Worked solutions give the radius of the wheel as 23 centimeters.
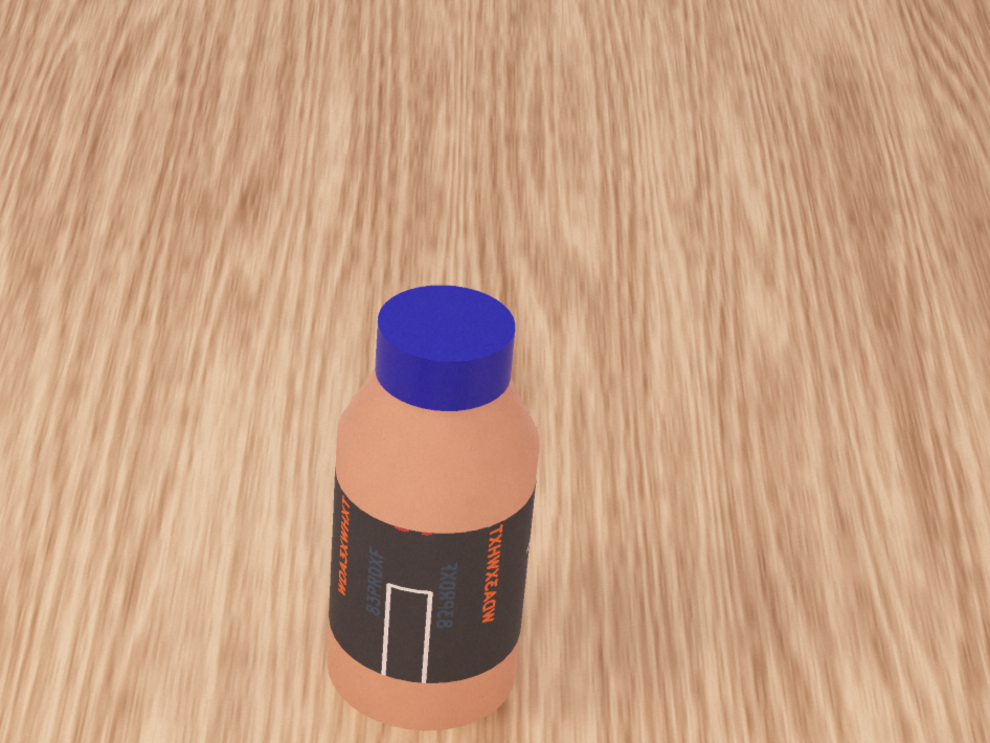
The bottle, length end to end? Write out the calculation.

Depth ≈ 55.0 cm
Opposite edges: (422, 730), (446, 285)
Size in pixels = √((446 - 422)² + (730 - 285)²) = 446 px
Focal length ≈ 2420 px
Actual size = depth × size in pixels / focal length = 55.0 × 446 / 2420 = 10.1 cm
